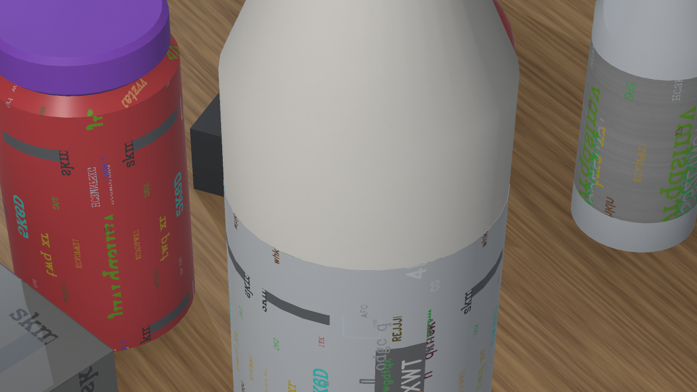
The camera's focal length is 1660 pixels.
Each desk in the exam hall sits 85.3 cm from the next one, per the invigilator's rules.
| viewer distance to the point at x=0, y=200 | 66.8 cm. |
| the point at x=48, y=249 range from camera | 56.6 cm. |
